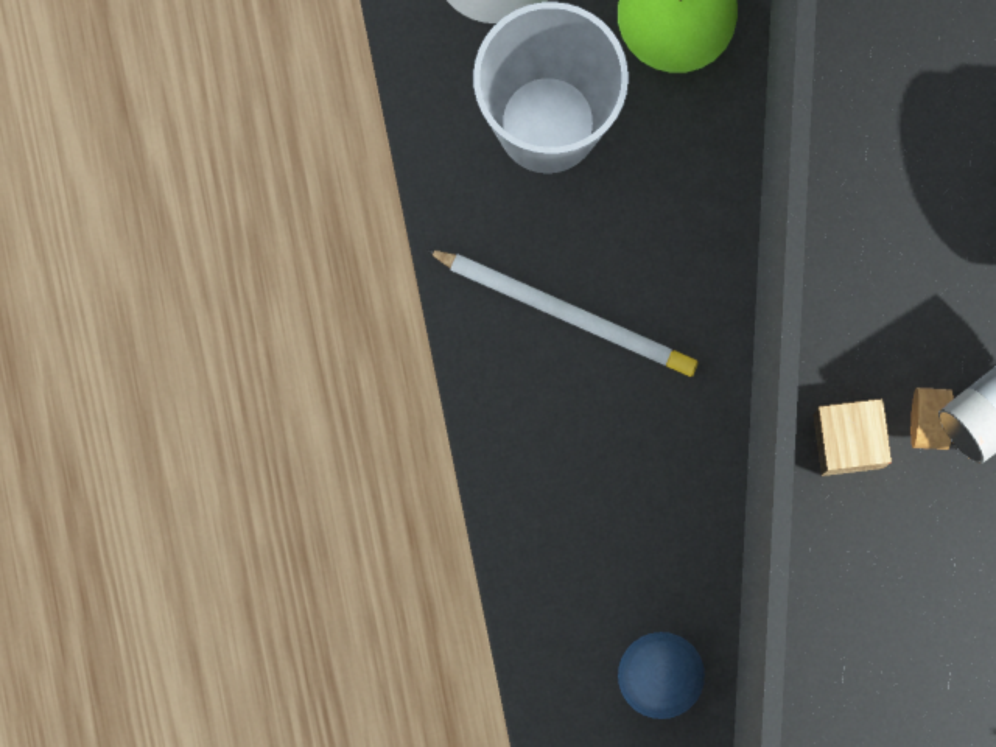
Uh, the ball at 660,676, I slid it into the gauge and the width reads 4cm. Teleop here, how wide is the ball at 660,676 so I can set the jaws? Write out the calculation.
True span = 4.0 cm (given)
So the width is 4.0 cm.
